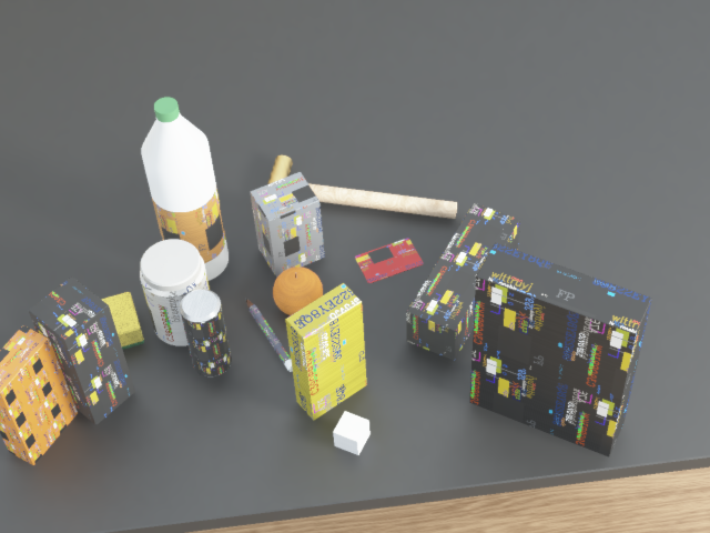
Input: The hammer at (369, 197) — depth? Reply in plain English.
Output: The camera is 1.96 m from the hammer at (369, 197).
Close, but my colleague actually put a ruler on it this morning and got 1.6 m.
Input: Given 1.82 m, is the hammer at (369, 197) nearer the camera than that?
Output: Yes.
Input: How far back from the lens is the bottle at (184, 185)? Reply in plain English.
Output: The depth is 1.42 m.
